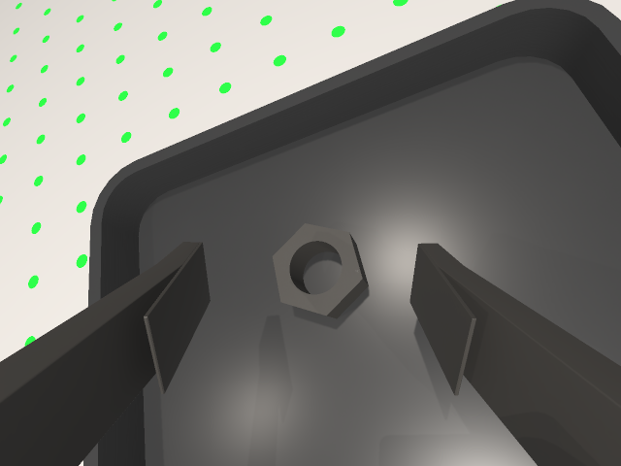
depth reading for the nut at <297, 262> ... 16.2 cm.
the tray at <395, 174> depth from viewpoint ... 17.4 cm.
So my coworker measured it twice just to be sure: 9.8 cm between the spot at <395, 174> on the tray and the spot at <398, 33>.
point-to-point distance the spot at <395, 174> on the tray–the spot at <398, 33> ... 9.8 cm.
